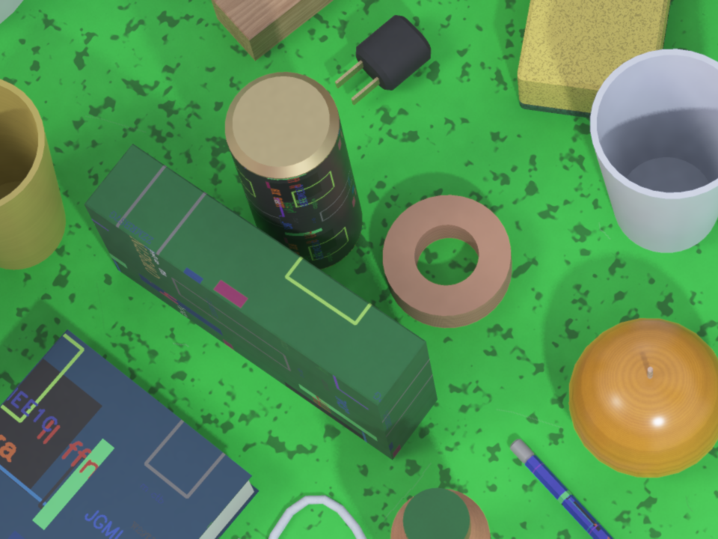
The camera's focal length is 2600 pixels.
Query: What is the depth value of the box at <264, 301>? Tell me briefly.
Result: 1.204 meters from the camera.
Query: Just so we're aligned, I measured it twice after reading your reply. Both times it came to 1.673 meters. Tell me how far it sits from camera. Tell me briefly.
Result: 1.673 meters.
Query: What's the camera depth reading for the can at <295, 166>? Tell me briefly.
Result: Depth: 1.644 meters.
